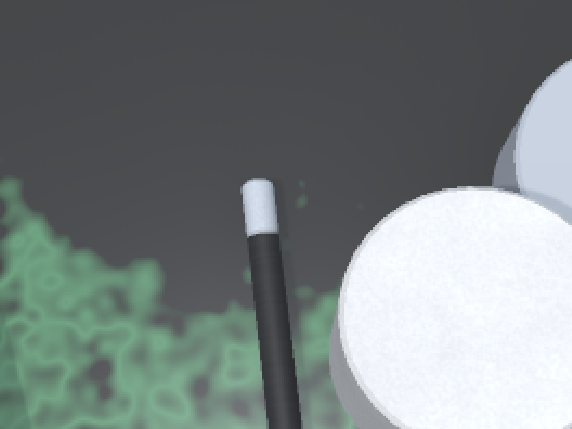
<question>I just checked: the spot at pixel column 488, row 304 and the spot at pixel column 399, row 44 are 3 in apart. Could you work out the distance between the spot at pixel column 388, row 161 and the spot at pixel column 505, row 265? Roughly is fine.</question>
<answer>2 in</answer>
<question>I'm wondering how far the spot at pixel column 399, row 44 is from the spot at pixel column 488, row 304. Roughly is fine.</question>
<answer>It comes to 3 in.</answer>
